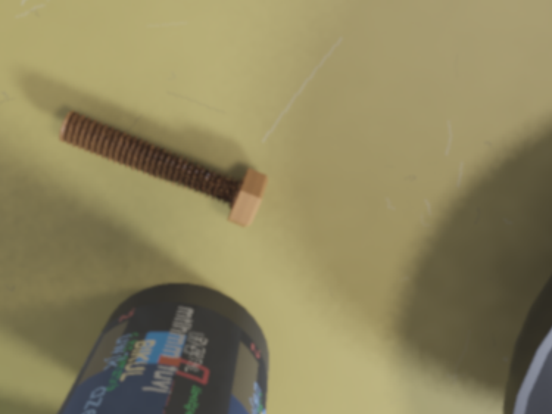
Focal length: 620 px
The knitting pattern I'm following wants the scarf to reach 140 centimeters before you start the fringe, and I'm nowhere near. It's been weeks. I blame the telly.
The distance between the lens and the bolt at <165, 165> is 21.1 centimeters.
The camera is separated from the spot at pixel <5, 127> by 22.3 centimeters.
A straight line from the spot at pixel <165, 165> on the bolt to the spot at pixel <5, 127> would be 6.2 centimeters long.
